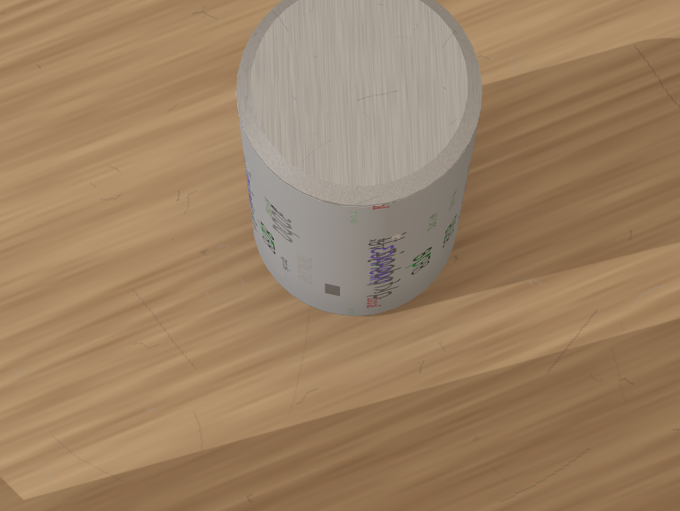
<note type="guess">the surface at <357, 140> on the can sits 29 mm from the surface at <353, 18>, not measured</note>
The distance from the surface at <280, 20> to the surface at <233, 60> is 129 mm.
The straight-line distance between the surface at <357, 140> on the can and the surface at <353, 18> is 35 mm.
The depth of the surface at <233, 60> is 673 mm.
